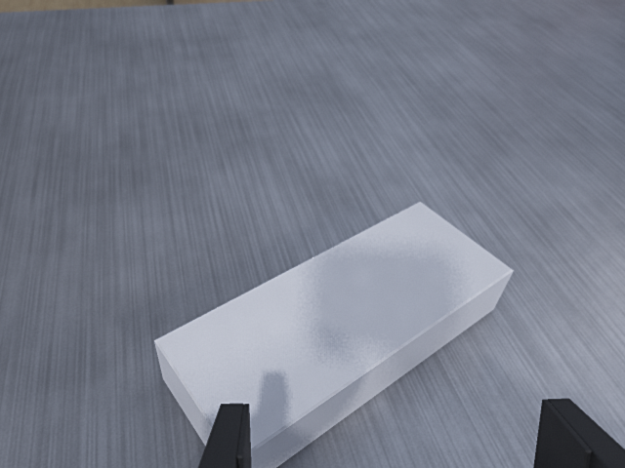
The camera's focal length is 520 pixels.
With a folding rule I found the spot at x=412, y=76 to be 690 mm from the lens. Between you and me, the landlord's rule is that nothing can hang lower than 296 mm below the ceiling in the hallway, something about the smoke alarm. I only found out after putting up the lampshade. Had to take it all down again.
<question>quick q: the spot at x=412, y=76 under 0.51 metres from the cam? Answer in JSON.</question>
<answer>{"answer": false}</answer>
